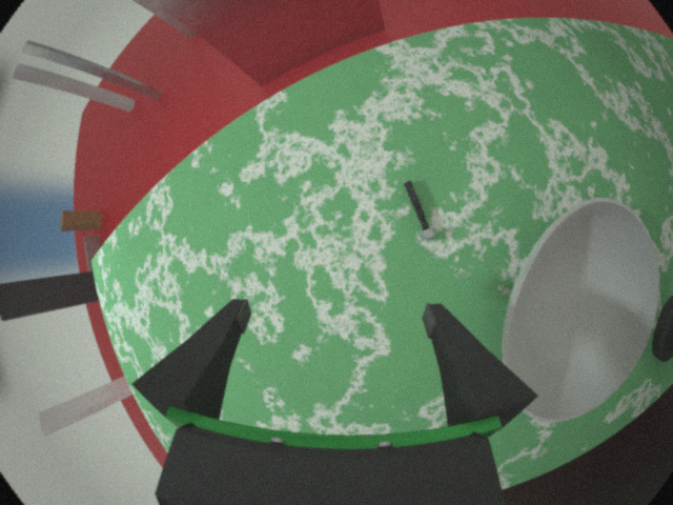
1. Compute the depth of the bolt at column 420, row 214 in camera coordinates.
around 7.5 inches
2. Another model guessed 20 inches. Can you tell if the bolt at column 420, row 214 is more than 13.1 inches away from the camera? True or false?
false
